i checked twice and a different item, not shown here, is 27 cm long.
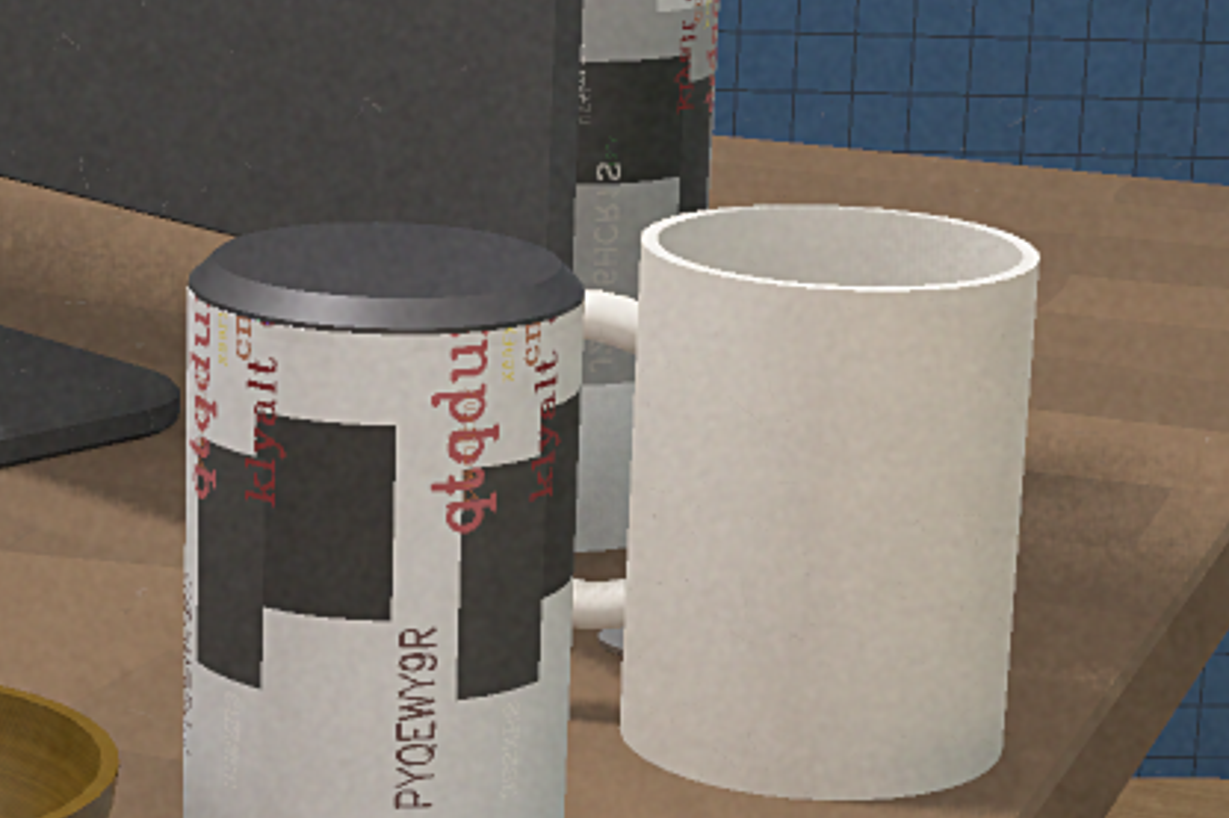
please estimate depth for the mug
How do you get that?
Real span: about 7.6 cm
Edge pixels: (630, 488), (1016, 517)
Apparent span = sqrt((1016 - 630)^2 + (517 - 488)^2) = 387 px
Focal length: about 4010 px
Distance from the camera = focal length * real span / apparent span = 4010 * 7.6 / 387 = 78.7 cm
